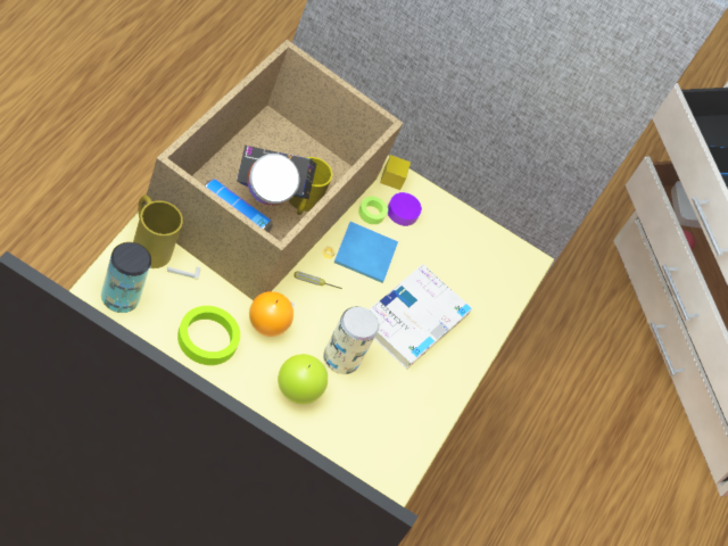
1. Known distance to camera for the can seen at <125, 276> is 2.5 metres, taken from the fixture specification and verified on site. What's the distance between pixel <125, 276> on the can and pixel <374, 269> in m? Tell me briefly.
Straight line: 0.48 metres.
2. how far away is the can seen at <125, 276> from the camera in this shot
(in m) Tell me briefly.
Depth: 2.5 metres.
